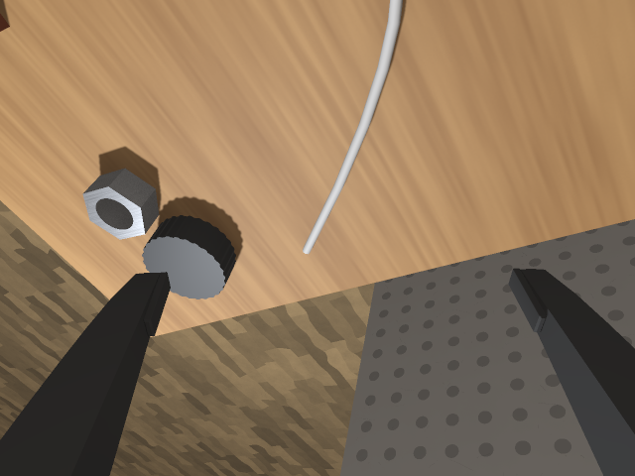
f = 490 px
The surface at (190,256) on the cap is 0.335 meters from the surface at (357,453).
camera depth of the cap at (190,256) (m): 0.229
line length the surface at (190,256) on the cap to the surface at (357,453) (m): 0.335
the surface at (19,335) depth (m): 1.879
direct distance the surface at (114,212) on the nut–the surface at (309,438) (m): 1.856
